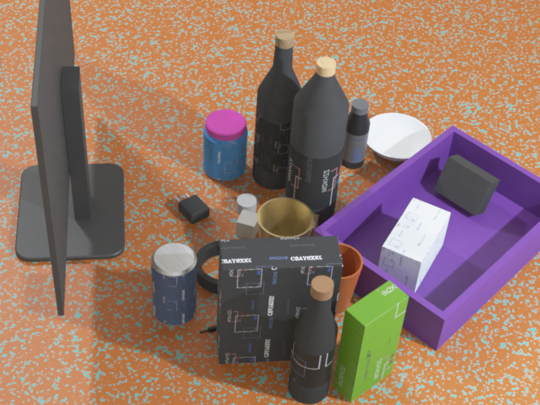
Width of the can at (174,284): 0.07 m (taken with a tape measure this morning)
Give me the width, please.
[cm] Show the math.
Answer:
Physical span ≈ 7.0 cm, as given
There's nothing to calculate: the width is 7.0 cm.
